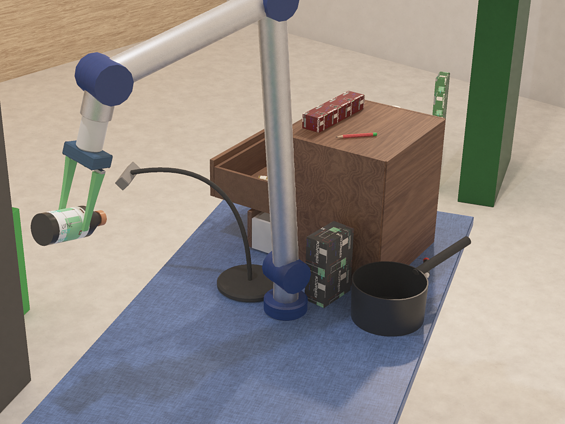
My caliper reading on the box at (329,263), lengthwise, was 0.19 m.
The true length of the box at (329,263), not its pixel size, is 0.19 m.
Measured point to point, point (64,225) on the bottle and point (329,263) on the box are 0.67 m apart.
